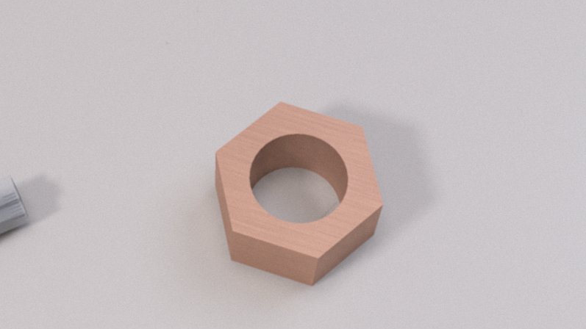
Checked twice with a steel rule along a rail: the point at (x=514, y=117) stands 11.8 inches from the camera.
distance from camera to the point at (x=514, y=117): 11.8 inches
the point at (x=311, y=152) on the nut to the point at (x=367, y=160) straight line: 0.6 inches
